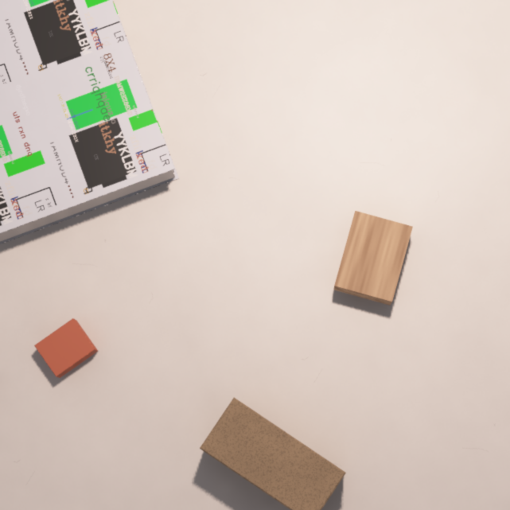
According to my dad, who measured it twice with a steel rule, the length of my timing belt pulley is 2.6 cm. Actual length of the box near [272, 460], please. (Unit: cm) 8.2 cm.
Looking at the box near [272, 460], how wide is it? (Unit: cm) 3.7 cm.
